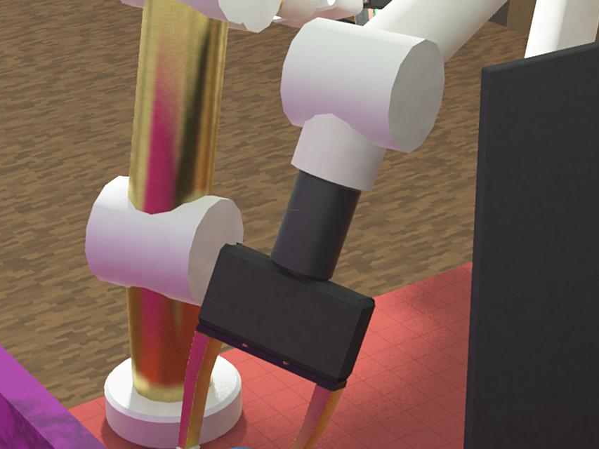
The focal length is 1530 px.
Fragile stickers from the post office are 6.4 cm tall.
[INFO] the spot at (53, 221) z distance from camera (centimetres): 338.2
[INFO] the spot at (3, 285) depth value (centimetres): 312
